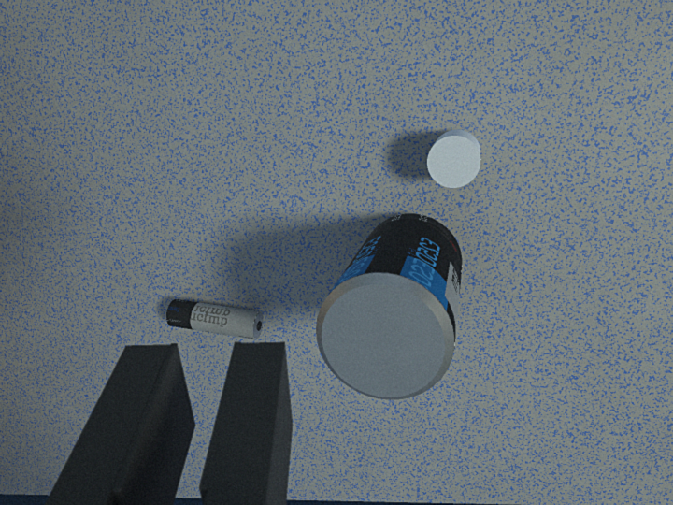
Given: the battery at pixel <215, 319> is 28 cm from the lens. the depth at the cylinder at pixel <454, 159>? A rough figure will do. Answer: The camera is 21 cm from the cylinder at pixel <454, 159>.
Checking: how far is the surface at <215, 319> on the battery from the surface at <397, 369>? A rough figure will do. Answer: 13 cm
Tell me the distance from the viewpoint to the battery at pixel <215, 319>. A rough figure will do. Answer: The camera is 28 cm from the battery at pixel <215, 319>.
